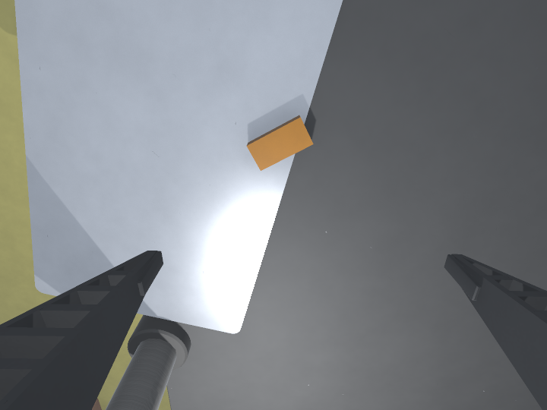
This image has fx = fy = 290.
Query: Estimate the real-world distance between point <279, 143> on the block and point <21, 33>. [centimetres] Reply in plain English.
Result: Approximately 27.6 cm.
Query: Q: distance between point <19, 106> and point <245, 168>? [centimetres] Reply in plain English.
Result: Roughly 104.6 cm in a straight line.
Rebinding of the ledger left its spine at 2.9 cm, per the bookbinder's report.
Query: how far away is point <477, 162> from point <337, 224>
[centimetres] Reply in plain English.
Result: They're about 17.2 cm apart.
